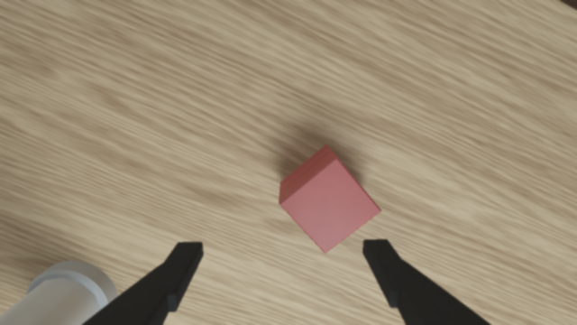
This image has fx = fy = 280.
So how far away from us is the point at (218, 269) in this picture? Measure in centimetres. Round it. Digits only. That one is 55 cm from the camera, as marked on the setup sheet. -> 55
